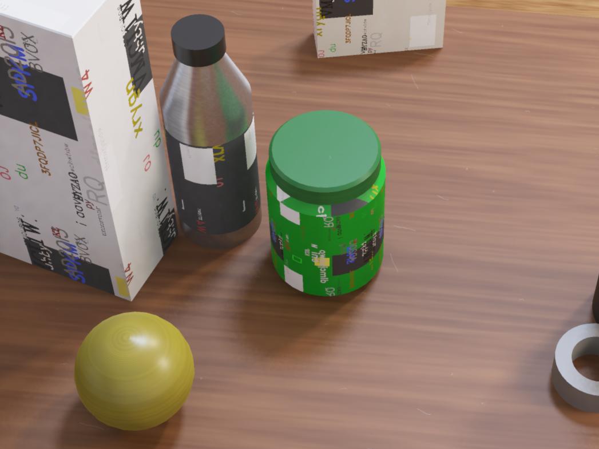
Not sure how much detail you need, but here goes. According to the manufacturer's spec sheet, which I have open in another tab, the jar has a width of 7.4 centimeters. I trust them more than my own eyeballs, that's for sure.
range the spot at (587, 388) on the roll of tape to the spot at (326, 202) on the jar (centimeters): 20
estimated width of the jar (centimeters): 7.4
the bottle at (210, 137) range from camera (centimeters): 80.6
